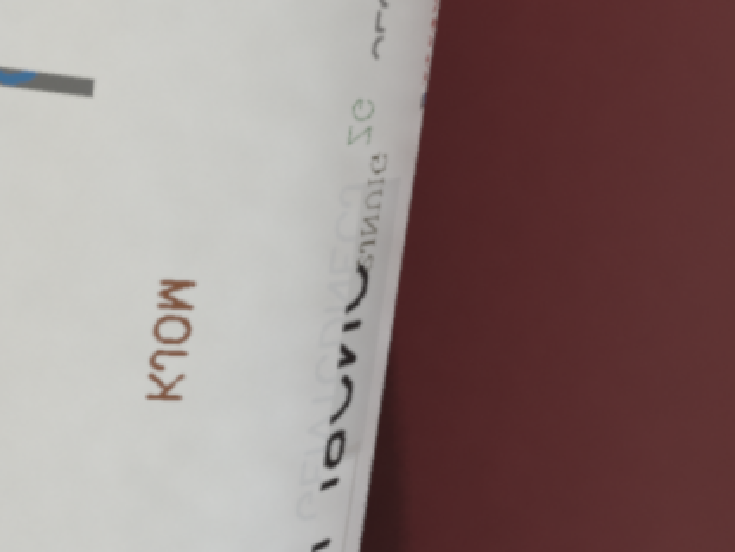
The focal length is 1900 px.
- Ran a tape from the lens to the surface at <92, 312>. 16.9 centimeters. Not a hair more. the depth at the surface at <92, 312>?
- 16.9 centimeters
